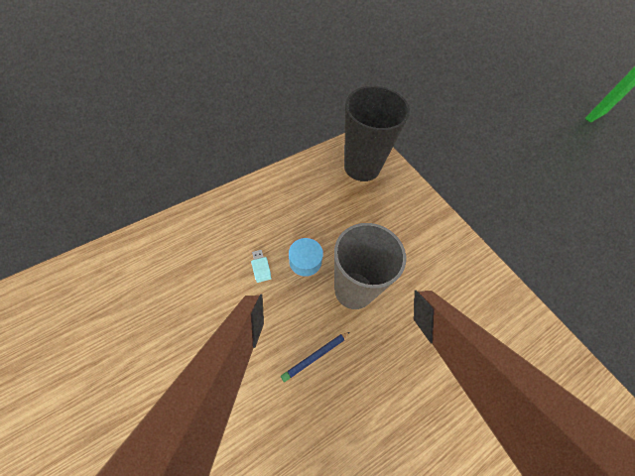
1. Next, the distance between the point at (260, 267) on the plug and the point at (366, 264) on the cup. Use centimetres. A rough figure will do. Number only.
12
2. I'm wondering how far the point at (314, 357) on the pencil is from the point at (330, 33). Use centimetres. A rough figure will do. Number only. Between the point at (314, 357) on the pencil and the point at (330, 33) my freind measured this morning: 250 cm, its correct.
250
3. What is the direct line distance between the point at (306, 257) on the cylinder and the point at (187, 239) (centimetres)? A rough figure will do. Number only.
16
